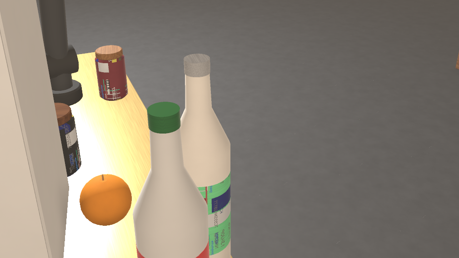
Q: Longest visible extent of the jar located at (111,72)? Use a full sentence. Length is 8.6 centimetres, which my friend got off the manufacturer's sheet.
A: Along its longest axis, the jar located at (111,72) measures 8.6 centimetres.
